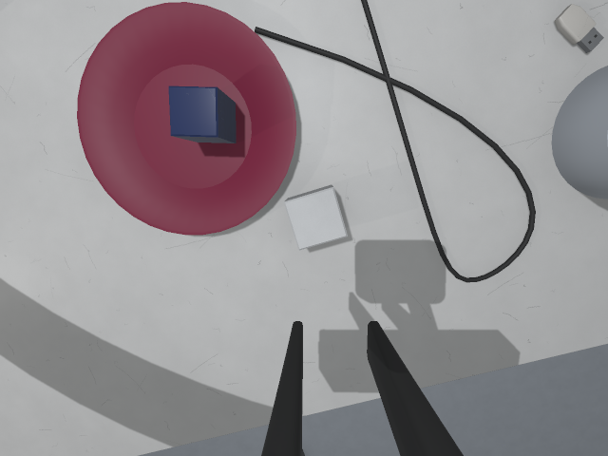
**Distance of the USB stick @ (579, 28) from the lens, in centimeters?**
22.4

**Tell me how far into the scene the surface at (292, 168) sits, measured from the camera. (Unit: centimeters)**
25.9

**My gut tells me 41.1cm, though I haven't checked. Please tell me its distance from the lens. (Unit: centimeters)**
25.9

